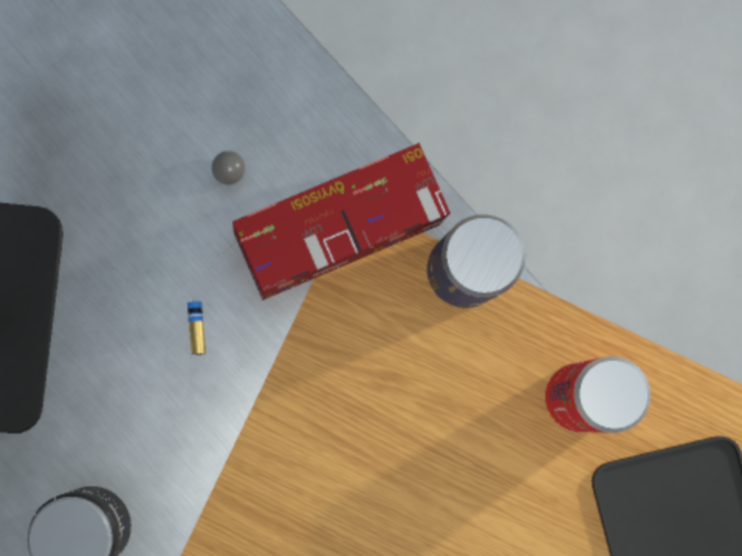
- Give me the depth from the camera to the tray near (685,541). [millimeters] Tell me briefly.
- About 1210 millimeters from the camera.
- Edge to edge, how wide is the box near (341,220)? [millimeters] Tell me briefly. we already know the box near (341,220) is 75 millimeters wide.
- 75 millimeters wide.
